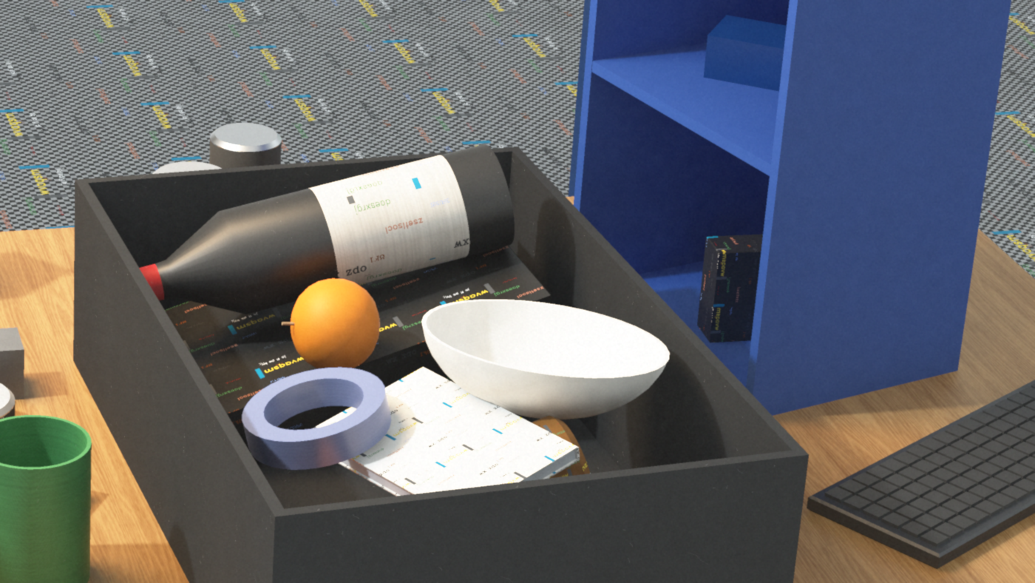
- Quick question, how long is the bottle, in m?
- The overall length of the bottle works out to 0.31 m.
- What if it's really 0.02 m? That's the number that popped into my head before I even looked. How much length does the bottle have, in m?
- The true length of the bottle, not its pixel size, is 0.31 m.
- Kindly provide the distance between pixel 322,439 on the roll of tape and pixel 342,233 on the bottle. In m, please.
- Going straight from pixel 322,439 on the roll of tape to pixel 342,233 on the bottle covers 0.31 m.
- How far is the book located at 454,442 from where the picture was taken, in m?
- The depth of the book located at 454,442 is 2.22 m.
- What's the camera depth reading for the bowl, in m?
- The bowl has a depth from the camera of 2.39 m.
